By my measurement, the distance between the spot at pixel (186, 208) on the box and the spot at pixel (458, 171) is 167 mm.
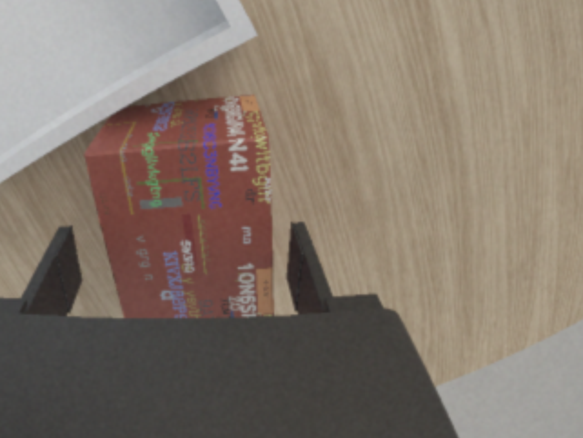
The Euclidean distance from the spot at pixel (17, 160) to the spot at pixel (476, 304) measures 312 mm.
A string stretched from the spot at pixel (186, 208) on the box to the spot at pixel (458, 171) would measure 167 mm.
